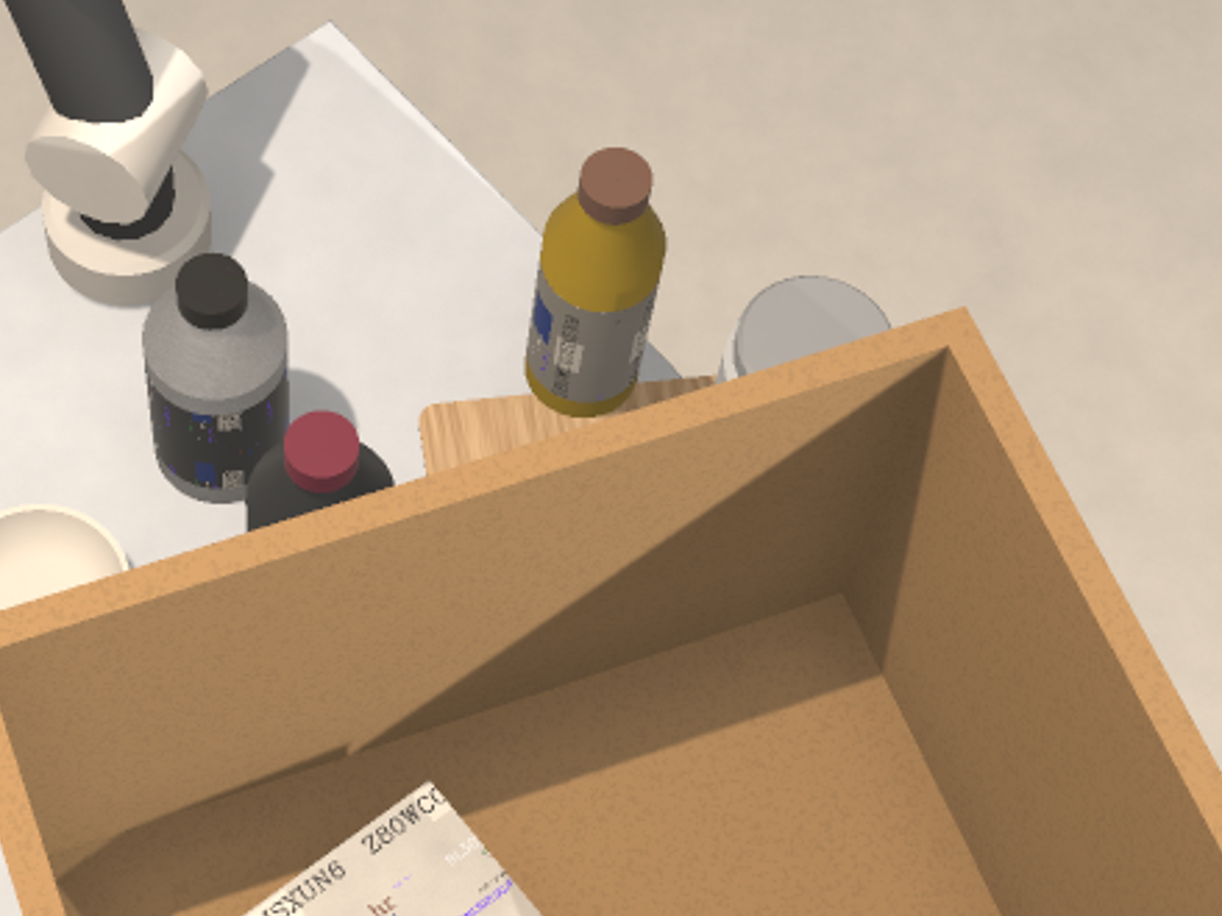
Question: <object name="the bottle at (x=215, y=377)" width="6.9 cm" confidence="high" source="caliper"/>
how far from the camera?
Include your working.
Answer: Physical size ~ 6.9 cm (from the question)
Edges: (146, 378), (288, 378)
Apparent size = 288 - 146 = 142 px
Focal length ~ 2590 px
Distance from the camera = focal length * physical size / apparent size = 2590 * 6.9 / 142 = 125.9 cm
